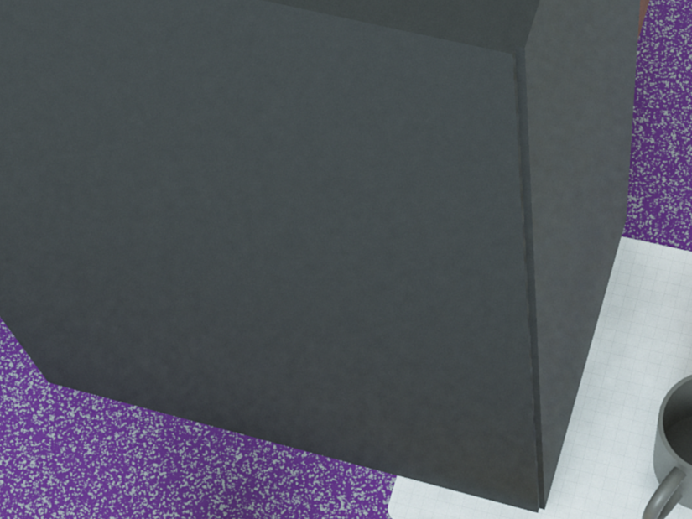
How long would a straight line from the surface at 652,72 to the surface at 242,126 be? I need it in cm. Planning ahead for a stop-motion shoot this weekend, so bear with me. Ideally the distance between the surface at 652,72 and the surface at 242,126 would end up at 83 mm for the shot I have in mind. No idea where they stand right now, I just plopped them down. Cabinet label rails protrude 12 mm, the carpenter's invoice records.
The straight-line distance between the surface at 652,72 and the surface at 242,126 is 60.8 centimeters.

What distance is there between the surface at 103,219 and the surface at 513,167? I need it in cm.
The Euclidean distance from the surface at 103,219 to the surface at 513,167 measures 28.6 centimeters.

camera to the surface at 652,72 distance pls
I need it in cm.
The surface at 652,72 has a depth from the camera of 134.2 centimeters.

